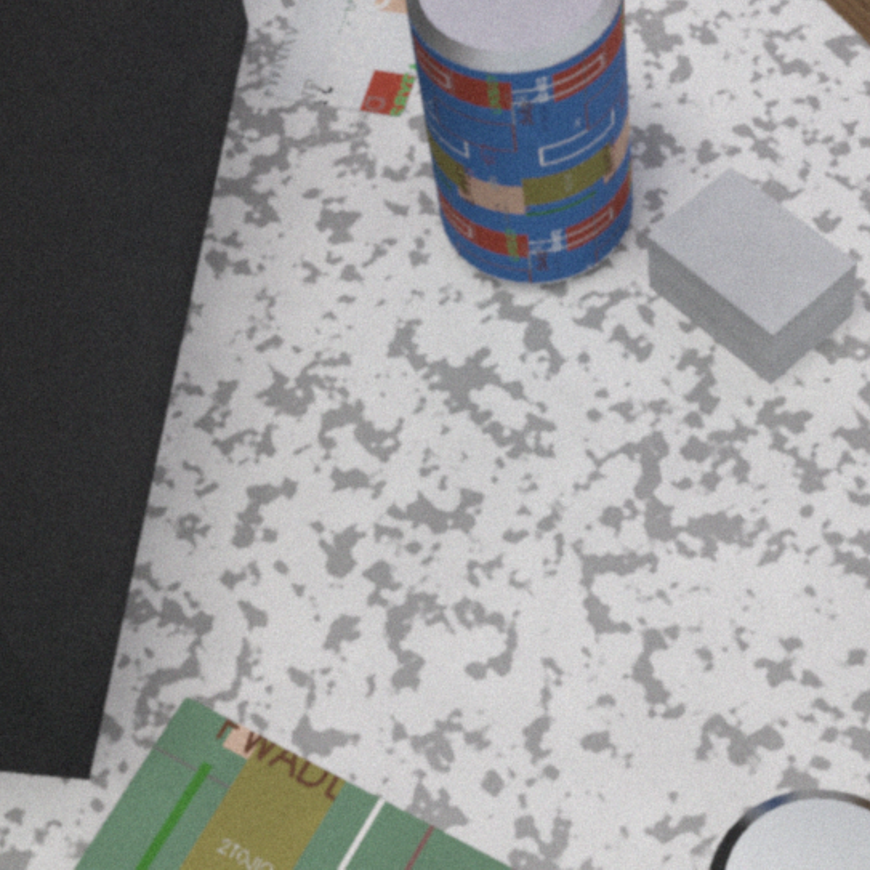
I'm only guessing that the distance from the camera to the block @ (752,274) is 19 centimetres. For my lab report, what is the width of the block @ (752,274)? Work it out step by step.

Distance from the camera: about 74.0 cm
Edges: (675, 211), (827, 334)
Size in the image = sqrt((827 - 675)^2 + (334 - 211)^2) = 196 px
Focal length: about 2290 px
Actual size = distance from the camera * size in the image / focal length = 74.0 * 196 / 2290 = 6.3 cm
